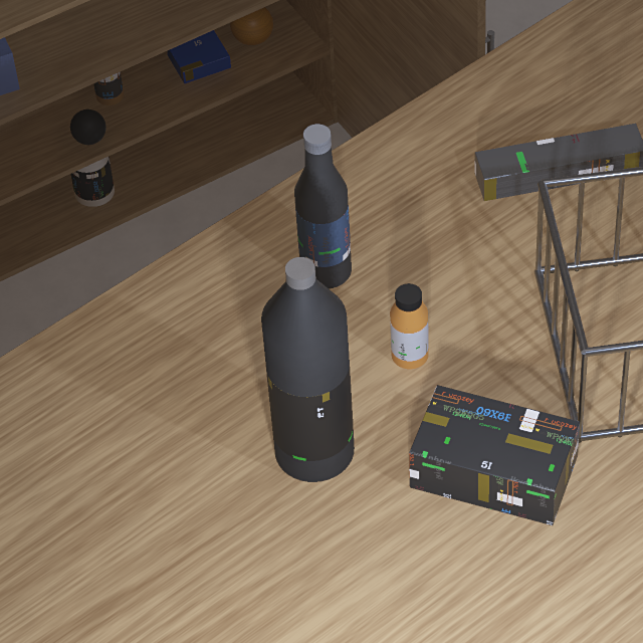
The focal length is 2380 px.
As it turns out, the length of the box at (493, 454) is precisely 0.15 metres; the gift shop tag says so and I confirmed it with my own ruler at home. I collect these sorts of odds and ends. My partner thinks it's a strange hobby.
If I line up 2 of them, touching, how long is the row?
That comes to 0.3 metres.
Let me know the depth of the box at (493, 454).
The camera is 2.25 metres from the box at (493, 454).
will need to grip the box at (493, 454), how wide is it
0.1 metres
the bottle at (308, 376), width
0.08 metres wide.
